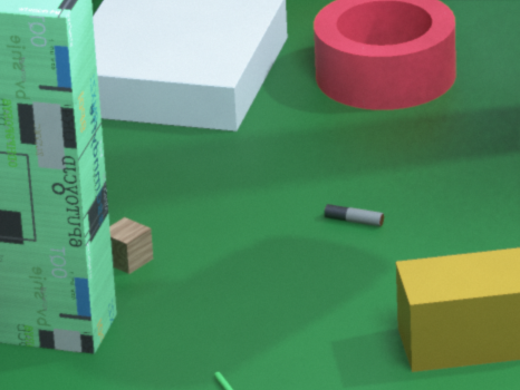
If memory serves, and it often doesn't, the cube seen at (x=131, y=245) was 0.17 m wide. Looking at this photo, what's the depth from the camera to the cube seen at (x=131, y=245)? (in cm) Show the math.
Actual size ~ 3.0 cm
Opposite edges: (112, 246), (151, 243)
Size in the image = sqrt((151 - 112)**2 + (246 - 243)**2) = 39 px
Focal length ~ 3380 px
Distance from the camera = focal length * actual size / size in the image = 3380 * 3.0 / 39 = 260.0 cm
